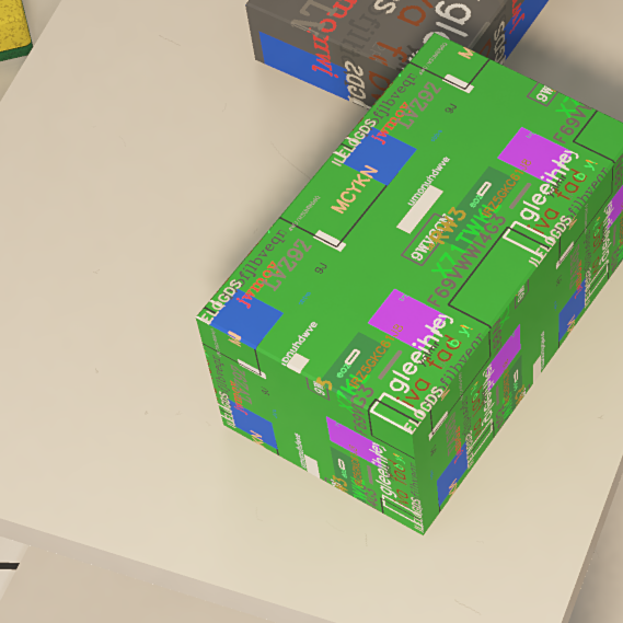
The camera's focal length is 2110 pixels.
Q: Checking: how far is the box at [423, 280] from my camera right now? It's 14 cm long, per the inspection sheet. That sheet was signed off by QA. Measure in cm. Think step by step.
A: Actual size = 14.0 cm (from the question)
Edges: (285, 459), (553, 90)
Apparent size = sqrt((553 - 285)^2 + (459 - 90)^2) = 456 px
Depth = focal length * actual size / apparent size = 2110 * 14.0 / 456 = 64.8 cm
